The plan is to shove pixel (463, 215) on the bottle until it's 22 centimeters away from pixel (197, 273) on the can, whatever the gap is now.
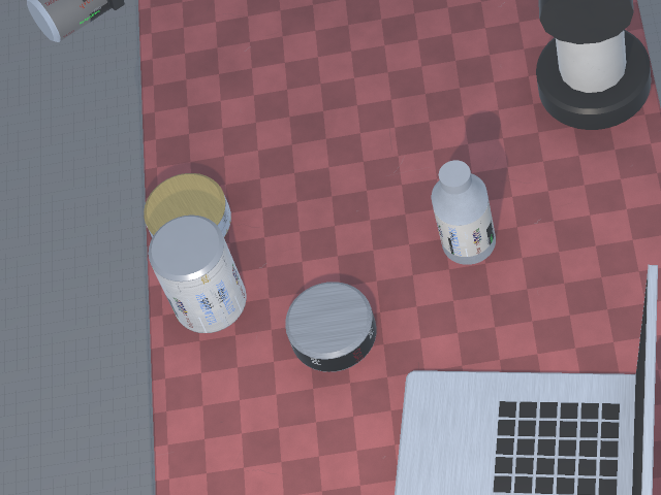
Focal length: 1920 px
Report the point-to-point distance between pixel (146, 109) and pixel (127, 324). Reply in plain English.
Just about 66 centimeters.
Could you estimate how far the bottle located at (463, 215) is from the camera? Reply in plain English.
Close to 181 centimeters.
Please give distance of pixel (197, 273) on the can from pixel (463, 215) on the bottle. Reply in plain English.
26 centimeters
